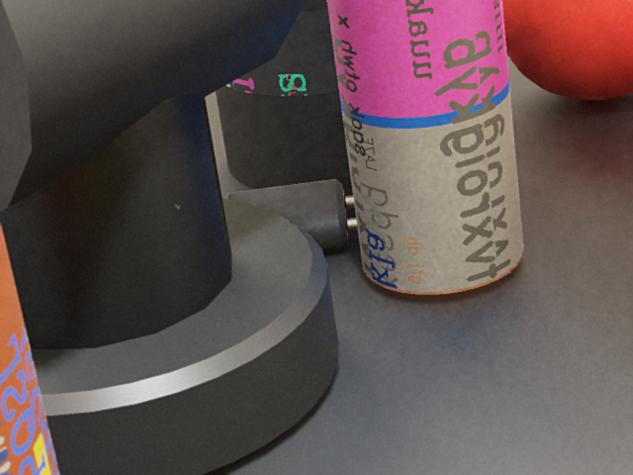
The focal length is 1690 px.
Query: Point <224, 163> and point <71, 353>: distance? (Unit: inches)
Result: around 8.3 in
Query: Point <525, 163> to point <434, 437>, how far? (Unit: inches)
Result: around 7.2 in
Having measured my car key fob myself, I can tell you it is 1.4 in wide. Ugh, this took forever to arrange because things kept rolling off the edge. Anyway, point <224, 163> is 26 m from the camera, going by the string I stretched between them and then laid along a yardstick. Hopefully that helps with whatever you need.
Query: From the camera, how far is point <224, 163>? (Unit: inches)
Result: 26 m can't be right. It looks like about 26 in.
